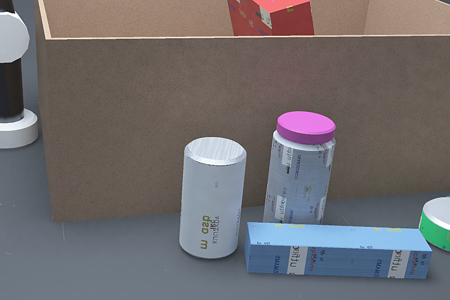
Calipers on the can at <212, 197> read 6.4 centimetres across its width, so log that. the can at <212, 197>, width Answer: The width of the can at <212, 197> is 6.4 centimetres.
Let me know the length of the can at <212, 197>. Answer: The true length of the can at <212, 197>, not its pixel size, is 13.4 centimetres.
